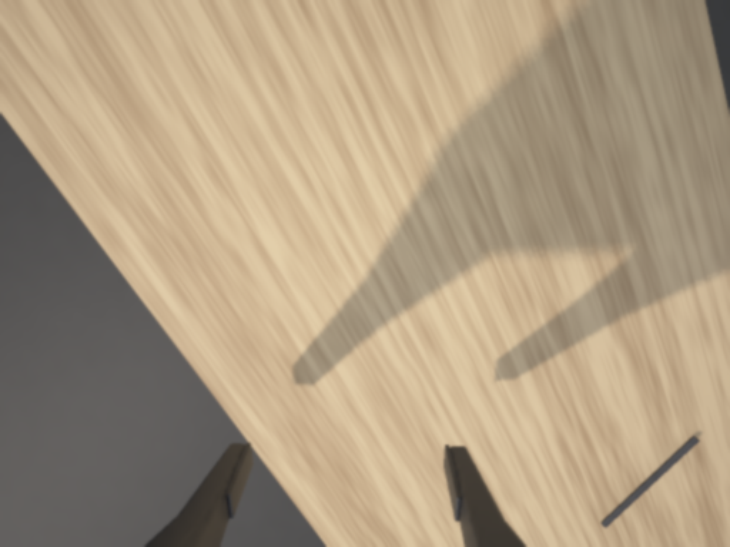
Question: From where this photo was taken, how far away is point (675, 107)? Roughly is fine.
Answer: 0.14 metres

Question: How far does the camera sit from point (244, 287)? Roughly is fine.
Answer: 0.16 metres

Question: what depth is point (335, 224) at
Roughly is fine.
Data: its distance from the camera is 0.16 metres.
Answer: 0.16 metres

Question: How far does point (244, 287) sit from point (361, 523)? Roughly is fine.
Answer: 0.14 metres

